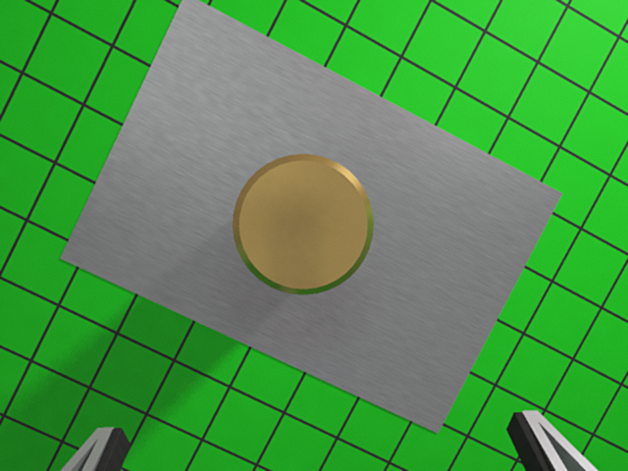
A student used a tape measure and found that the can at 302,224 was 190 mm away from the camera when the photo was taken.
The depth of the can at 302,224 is 190 mm.
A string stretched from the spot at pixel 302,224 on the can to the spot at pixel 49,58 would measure 251 mm.
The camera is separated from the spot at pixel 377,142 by 298 mm.
